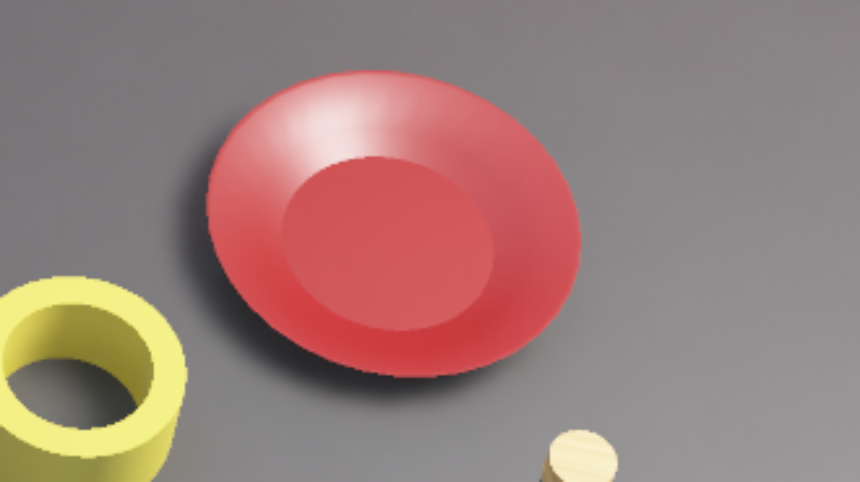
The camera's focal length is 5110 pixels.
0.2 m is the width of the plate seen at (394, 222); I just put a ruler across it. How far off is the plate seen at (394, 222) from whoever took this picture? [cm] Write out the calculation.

Physical size ≈ 20.0 cm, as given
Endpoints: (214, 164), (573, 283)
Apparent size = sqrt((573 - 214)^2 + (283 - 164)^2) = 378 px
Depth = focal length * physical size / apparent size = 5110 * 20.0 / 378 = 270.4 cm
